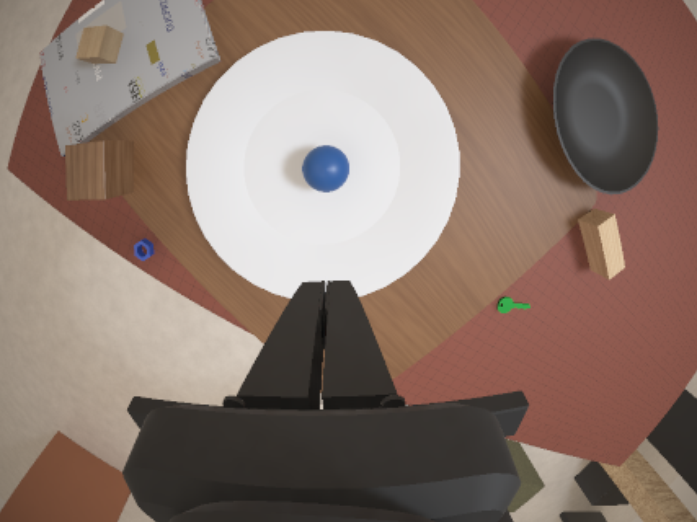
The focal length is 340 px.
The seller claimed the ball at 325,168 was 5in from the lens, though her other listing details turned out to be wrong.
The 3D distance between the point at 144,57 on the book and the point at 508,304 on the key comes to 18in.
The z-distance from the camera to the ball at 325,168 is 10in.
